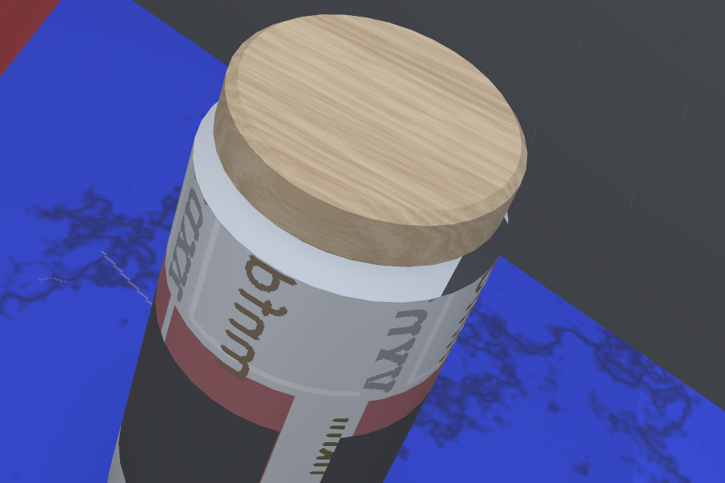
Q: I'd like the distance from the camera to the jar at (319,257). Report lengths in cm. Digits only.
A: 24
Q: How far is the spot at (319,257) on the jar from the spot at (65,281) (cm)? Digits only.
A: 17.1
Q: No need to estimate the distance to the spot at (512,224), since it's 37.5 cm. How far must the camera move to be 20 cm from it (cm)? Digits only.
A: 17.5
